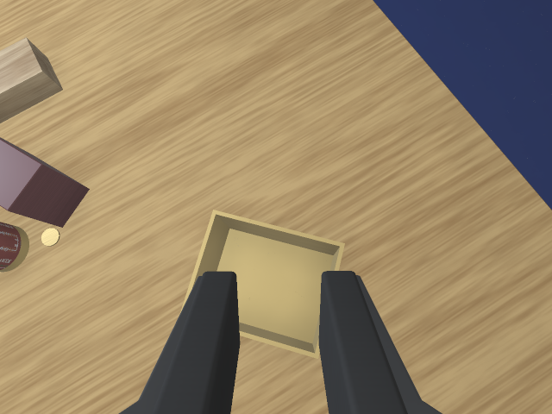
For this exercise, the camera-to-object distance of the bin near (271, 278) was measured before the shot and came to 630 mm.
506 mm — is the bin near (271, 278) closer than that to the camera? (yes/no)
No

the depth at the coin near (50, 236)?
Depth: 676 mm.

